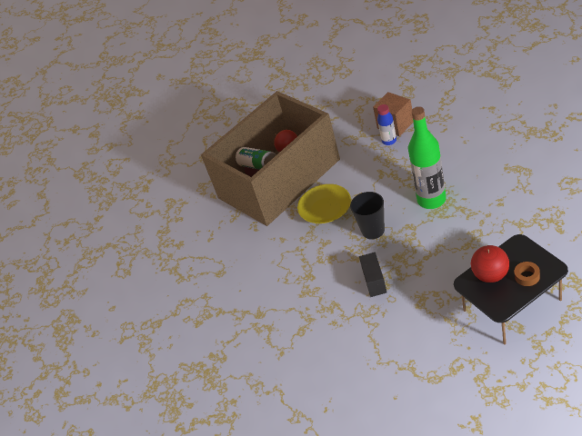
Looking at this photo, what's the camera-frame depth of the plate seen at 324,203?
2.36 meters.
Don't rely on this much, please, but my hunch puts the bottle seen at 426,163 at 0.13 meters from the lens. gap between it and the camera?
2.15 meters.
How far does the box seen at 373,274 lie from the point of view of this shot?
2.09 meters.
